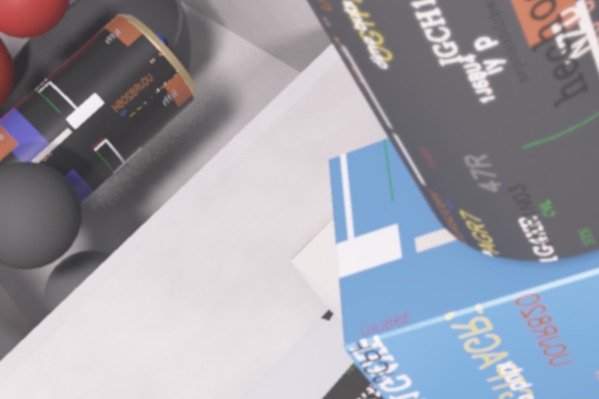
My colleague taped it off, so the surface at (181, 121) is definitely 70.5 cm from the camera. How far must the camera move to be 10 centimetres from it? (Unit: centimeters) 60.5 centimetres
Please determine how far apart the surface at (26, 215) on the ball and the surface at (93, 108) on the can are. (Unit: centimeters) about 8.5 centimetres
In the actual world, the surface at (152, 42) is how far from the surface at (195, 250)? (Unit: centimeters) about 15.3 centimetres
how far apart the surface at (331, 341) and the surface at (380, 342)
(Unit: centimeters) about 27.7 centimetres
